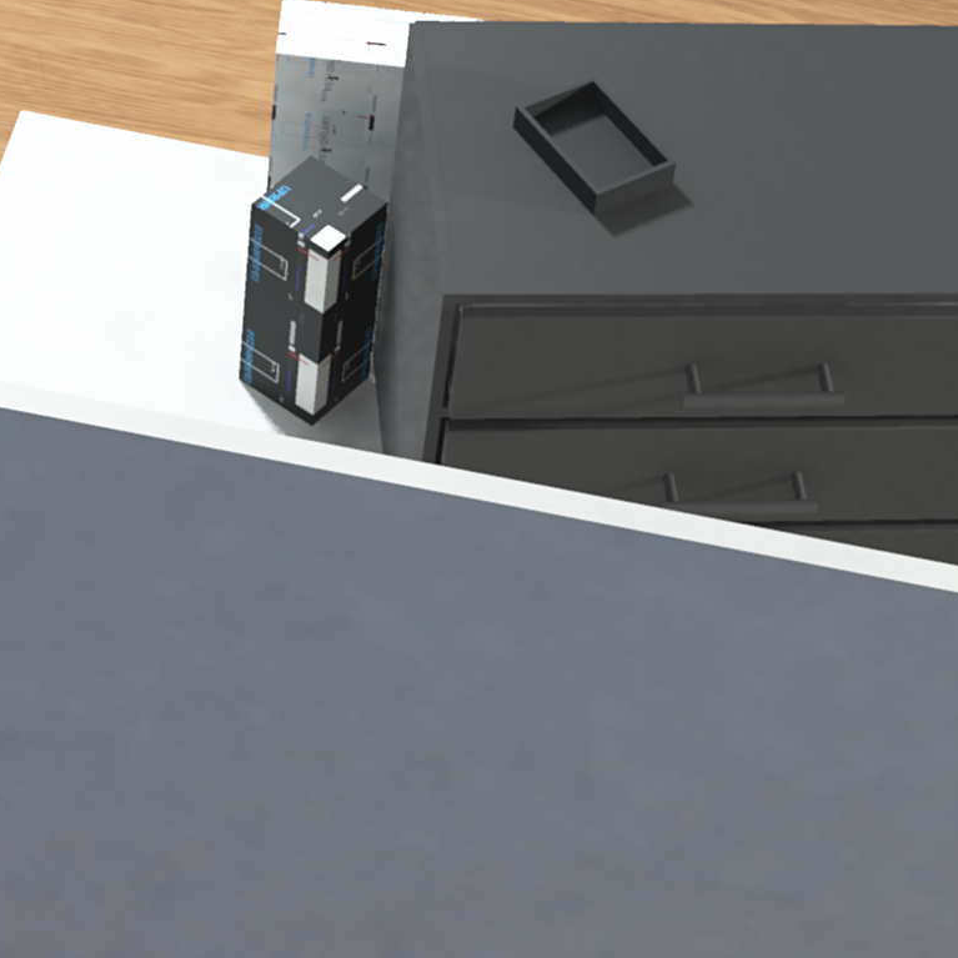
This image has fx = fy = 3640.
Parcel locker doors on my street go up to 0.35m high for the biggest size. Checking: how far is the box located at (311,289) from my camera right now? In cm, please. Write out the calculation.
Real span ≈ 10.1 cm
Edge pixels: (245, 283), (377, 298)
Apparent span = √((377 − 245)² + (298 − 283)²) = 133 px
Depth = focal length × real span ÷ apparent span = 3640 × 10.1 ÷ 133 = 276.4 cm
